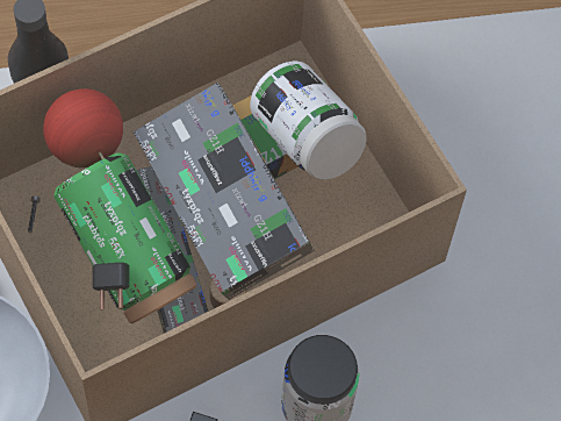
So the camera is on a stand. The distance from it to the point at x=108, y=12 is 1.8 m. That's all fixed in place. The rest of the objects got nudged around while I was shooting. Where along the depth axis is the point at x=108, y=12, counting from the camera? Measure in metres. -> 1.8 m
